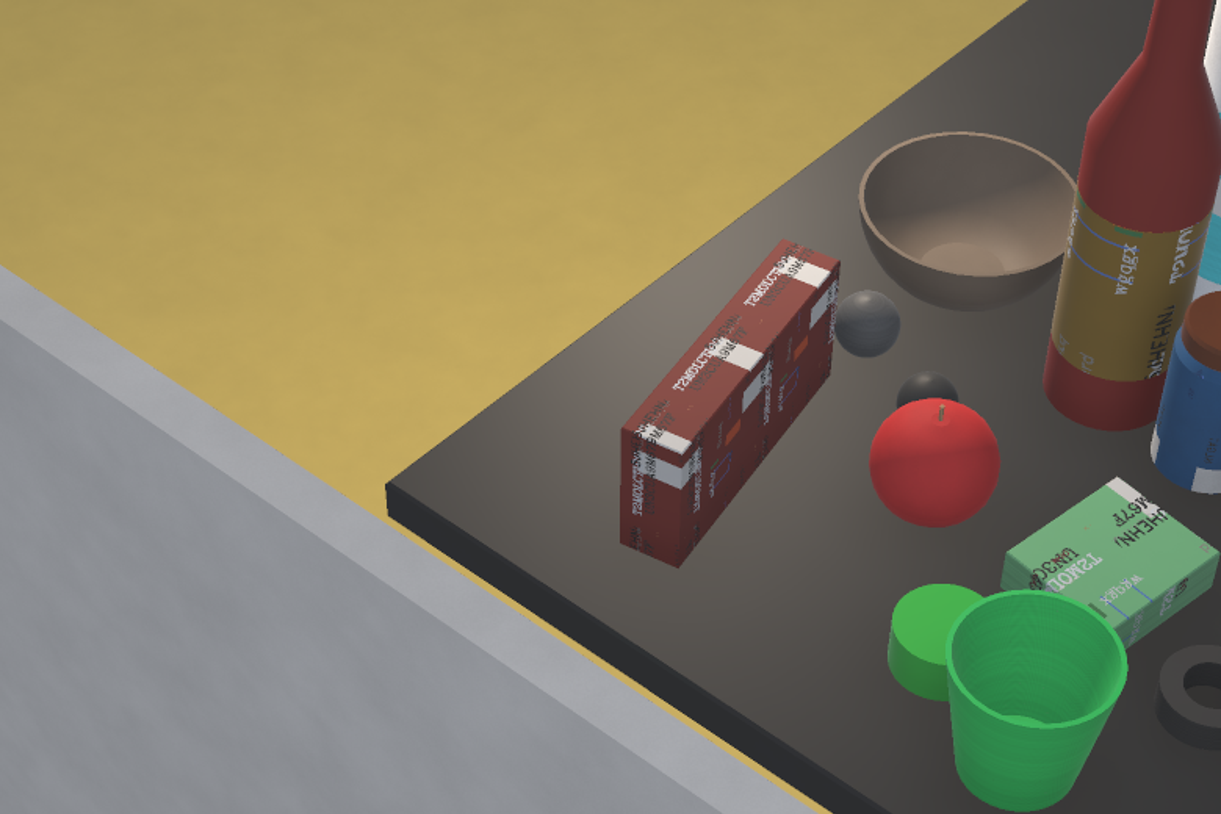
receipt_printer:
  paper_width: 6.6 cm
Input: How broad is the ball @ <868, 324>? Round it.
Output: The ball @ <868, 324> measures 4 cm across.
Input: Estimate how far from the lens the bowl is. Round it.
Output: The range from the camera to the bowl is 160 cm.
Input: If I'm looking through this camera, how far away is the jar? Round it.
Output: The jar has a depth from the camera of 139 cm.
